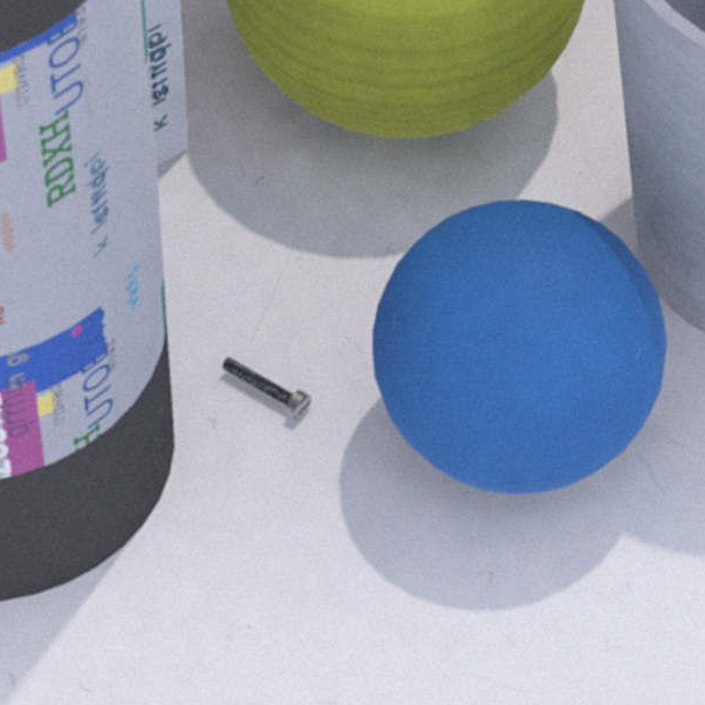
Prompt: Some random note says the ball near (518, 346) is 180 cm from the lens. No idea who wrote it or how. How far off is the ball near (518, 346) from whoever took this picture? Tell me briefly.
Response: Its depth is about 61.5 cm.

